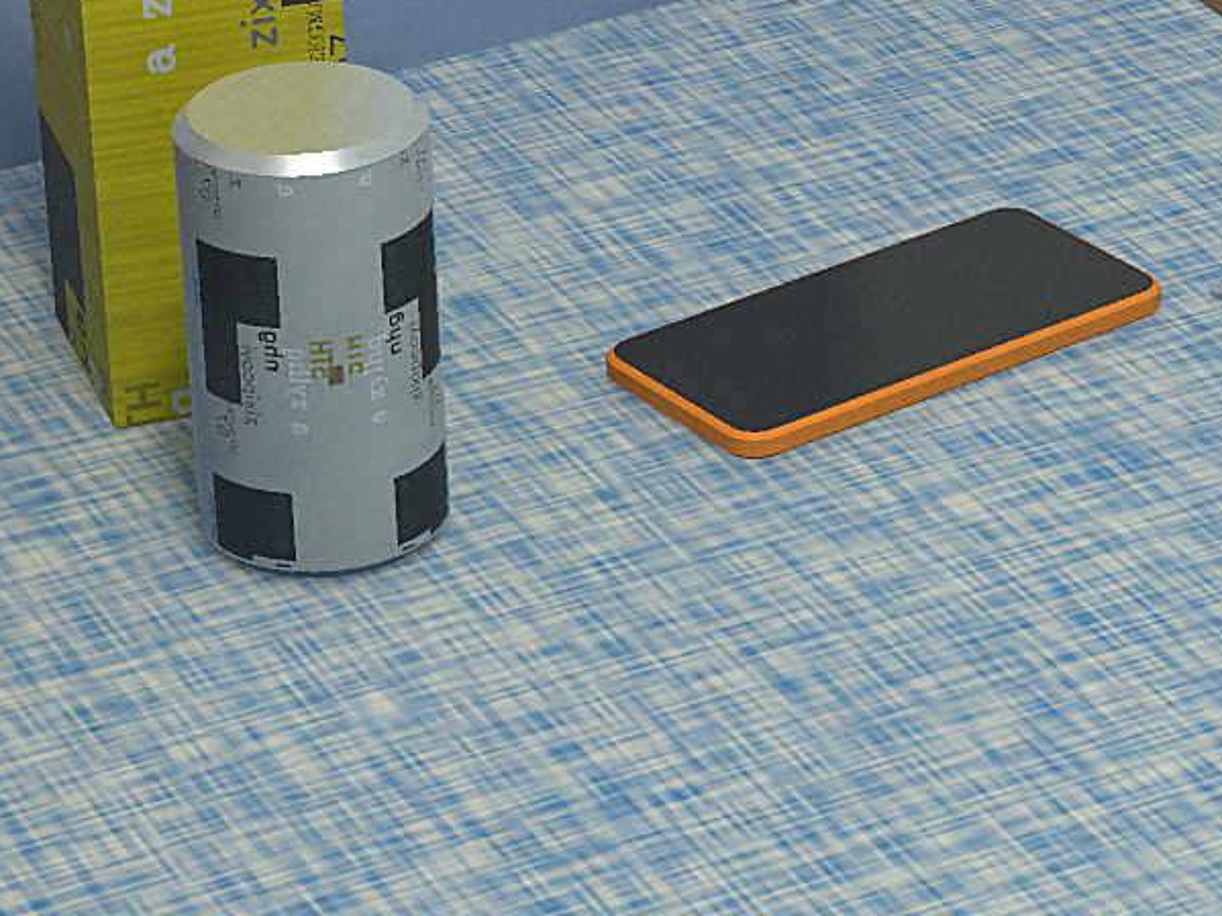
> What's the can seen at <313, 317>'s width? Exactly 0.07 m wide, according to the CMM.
0.07 m
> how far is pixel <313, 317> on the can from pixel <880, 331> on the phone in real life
approximately 0.22 m
